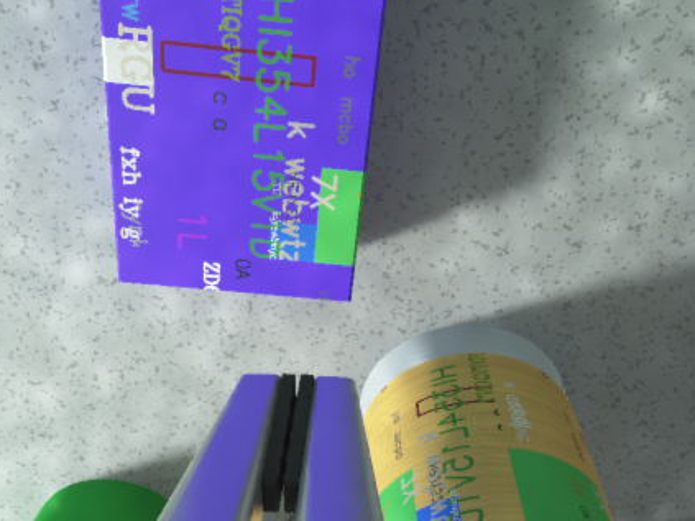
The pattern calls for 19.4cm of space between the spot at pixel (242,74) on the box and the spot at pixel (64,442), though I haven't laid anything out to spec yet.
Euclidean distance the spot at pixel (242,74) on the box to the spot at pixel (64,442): 16.1cm.
